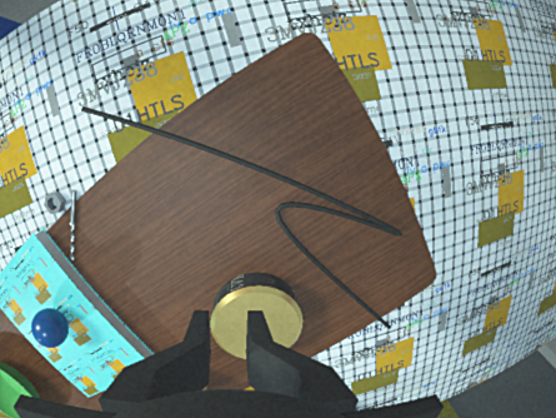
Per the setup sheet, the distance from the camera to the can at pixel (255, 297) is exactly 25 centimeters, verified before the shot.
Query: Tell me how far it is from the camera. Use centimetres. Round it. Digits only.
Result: 25
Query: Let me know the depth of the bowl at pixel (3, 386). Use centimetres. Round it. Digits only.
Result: 29
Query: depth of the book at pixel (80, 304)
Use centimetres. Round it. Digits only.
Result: 25
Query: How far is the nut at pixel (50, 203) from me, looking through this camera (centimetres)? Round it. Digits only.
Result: 24
